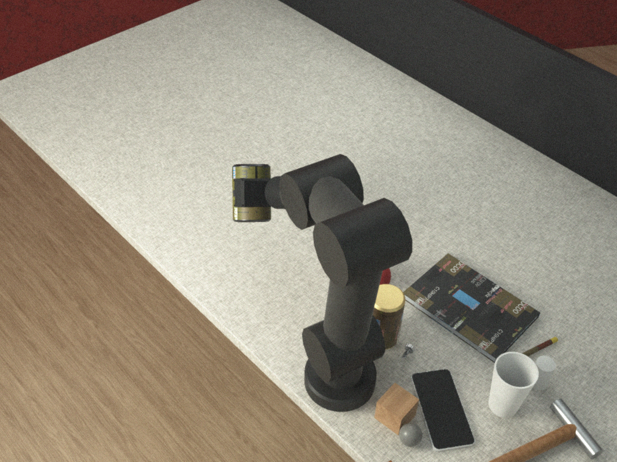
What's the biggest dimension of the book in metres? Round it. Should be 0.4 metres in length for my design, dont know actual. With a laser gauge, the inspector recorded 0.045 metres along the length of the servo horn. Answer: Roughly 0.2 metres
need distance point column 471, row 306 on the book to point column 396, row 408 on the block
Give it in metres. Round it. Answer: Roughly 0.3 metres
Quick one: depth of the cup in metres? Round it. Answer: Roughly 1.3 metres
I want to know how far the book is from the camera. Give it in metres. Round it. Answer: Roughly 1.5 metres
